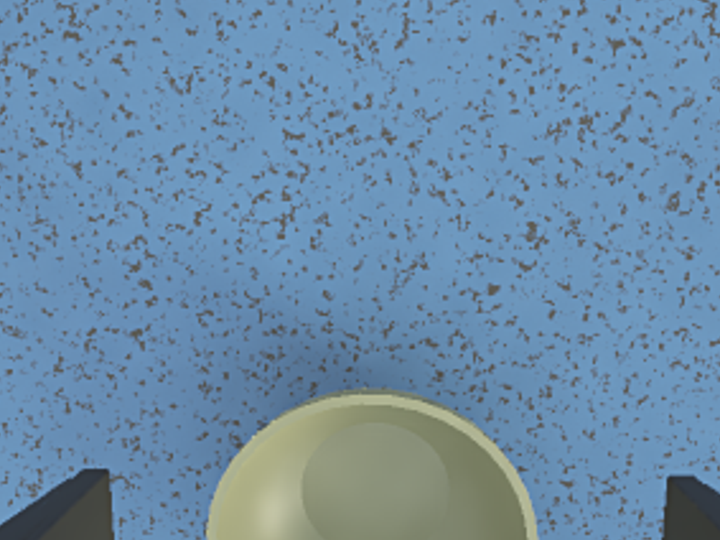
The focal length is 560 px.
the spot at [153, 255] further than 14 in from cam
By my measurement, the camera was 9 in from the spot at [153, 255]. no
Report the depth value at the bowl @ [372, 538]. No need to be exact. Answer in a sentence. The distance from the camera to the bowl @ [372, 538] is 9 in.
